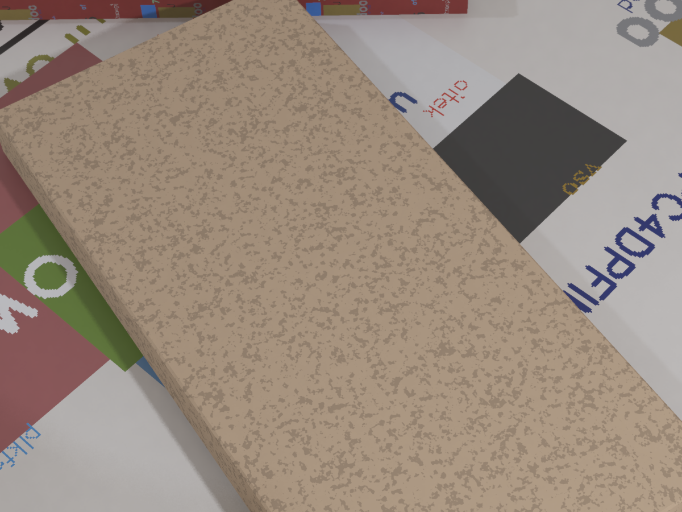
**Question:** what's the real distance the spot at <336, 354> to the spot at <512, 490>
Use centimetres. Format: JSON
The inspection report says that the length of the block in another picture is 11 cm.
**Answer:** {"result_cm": 7}

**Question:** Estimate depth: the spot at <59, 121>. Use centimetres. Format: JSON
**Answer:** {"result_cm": 52}

